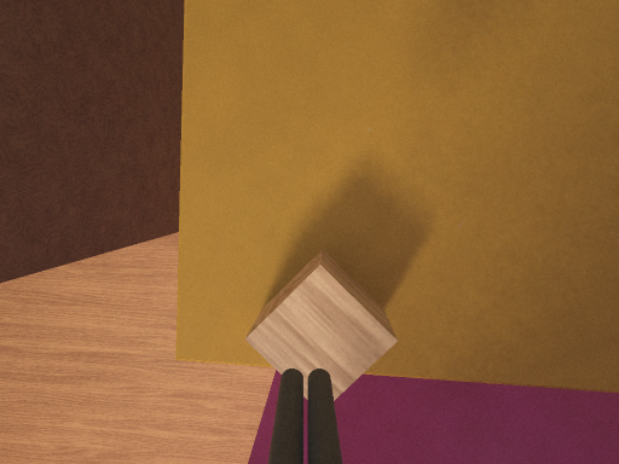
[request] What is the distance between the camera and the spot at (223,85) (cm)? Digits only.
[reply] 22.2
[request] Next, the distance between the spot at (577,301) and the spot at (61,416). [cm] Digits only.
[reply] 114.5
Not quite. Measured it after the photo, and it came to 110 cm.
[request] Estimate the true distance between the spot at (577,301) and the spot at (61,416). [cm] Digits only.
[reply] 110
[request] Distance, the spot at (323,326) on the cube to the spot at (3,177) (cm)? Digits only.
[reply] 37.9
